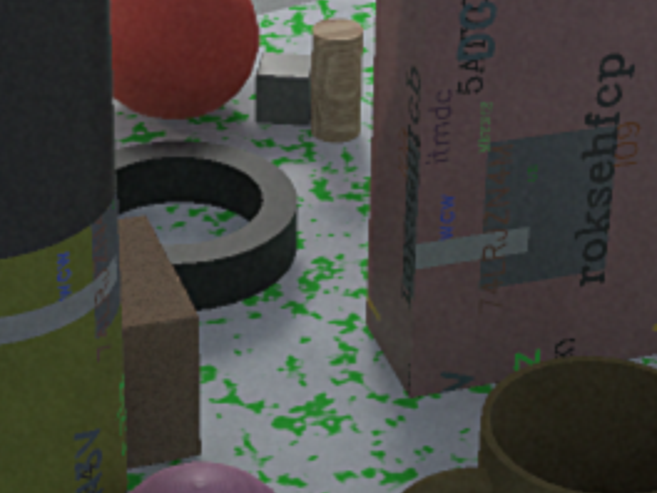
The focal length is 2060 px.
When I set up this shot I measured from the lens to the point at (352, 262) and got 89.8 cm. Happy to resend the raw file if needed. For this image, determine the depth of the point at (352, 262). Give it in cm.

89.8 cm

